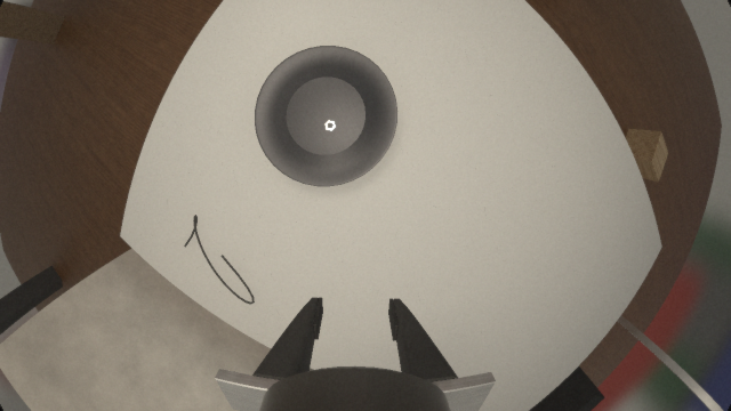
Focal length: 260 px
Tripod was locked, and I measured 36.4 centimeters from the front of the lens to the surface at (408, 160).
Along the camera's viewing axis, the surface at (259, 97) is 31.2 centimeters out.
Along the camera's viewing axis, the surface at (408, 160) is 36.4 centimeters out.
